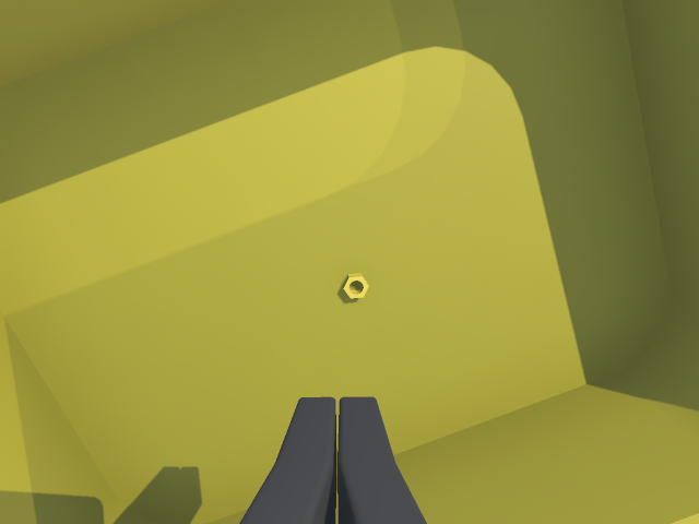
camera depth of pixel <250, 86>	18.3 centimeters
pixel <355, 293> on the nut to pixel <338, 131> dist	6.8 centimeters
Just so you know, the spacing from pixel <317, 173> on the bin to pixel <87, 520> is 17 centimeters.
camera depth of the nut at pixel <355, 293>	19.7 centimeters
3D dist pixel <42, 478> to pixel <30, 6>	16.2 centimeters
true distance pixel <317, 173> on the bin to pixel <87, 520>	17 centimeters
